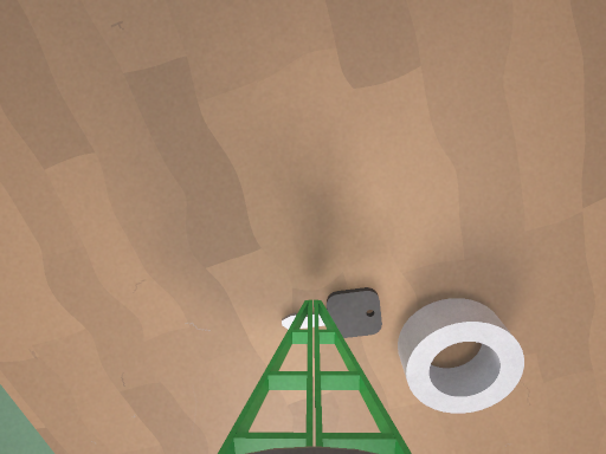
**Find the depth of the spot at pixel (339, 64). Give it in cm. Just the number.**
13.9

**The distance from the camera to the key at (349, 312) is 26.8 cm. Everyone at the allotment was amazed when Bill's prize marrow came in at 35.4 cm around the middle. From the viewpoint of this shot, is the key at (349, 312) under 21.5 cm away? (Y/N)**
N

